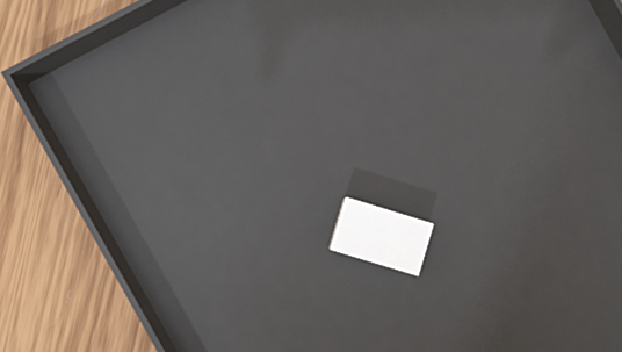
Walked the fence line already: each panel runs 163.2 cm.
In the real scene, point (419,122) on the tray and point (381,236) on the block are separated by 4.5 cm, point to point.
